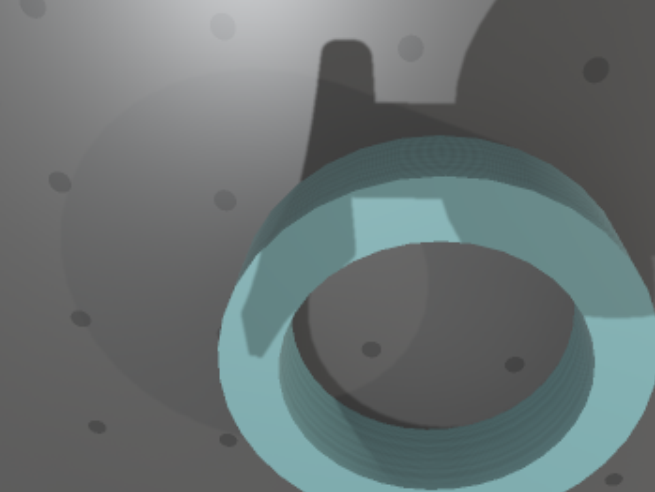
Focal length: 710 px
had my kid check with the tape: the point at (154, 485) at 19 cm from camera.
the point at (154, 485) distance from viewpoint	19 cm.
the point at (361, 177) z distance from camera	12.7 cm.
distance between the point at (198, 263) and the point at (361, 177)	4.7 cm.
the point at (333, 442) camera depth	15.8 cm.
